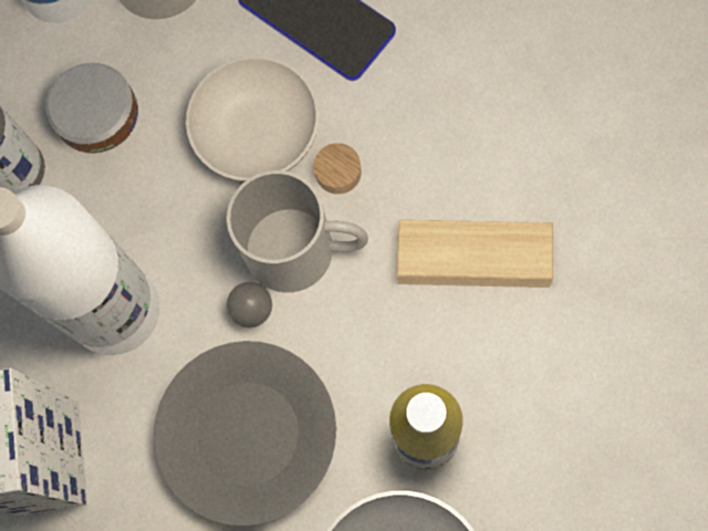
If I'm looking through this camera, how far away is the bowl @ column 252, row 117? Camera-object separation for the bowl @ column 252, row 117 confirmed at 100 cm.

100 cm

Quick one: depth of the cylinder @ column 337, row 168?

96.7 cm

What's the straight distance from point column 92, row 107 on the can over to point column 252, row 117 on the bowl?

13.8 cm

